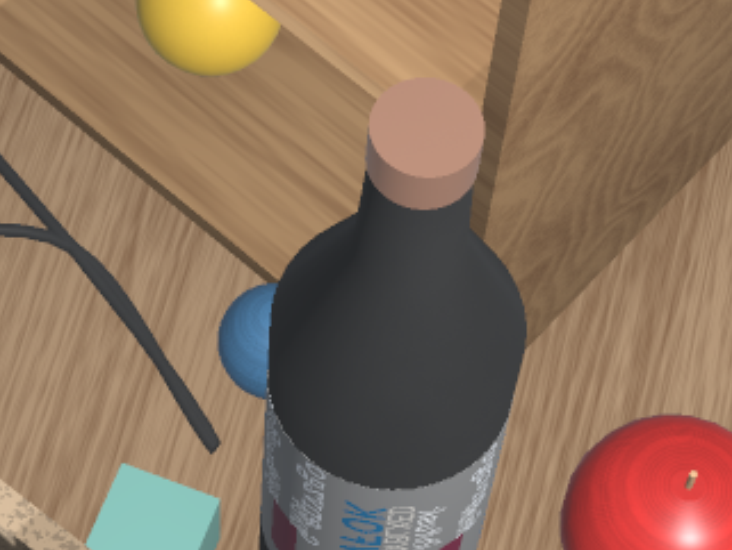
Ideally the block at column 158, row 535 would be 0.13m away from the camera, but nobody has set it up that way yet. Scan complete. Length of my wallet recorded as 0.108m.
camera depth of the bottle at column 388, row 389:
0.773m
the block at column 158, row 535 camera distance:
0.928m
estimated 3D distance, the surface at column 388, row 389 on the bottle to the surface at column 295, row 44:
0.308m
